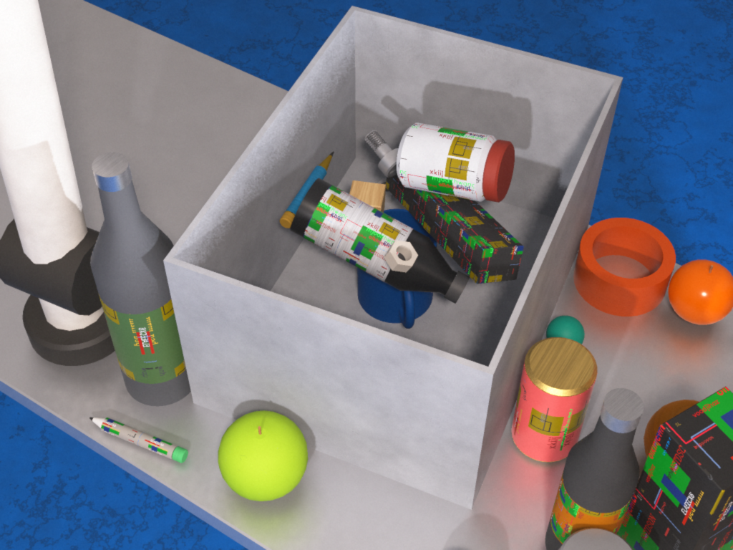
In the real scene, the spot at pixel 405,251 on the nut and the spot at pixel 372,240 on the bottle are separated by 34mm, point to point.
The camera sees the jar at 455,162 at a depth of 1048mm.
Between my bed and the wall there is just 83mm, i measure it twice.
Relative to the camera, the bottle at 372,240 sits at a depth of 1035mm.
